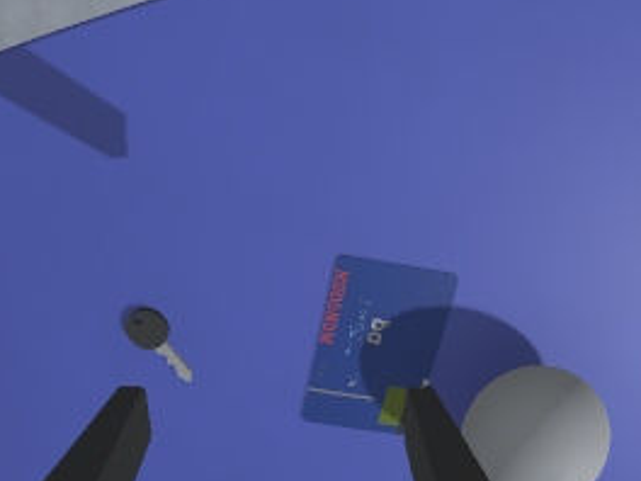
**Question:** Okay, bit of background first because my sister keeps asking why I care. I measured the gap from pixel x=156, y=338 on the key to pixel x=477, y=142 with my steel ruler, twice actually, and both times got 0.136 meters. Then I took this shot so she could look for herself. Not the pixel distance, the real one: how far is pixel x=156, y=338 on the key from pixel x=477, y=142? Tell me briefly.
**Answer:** Straight-line distance, pixel x=156, y=338 on the key to pixel x=477, y=142: 0.136 meters.

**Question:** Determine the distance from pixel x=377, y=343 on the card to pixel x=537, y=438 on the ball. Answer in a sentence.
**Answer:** A string stretched from pixel x=377, y=343 on the card to pixel x=537, y=438 on the ball would measure 0.069 meters.

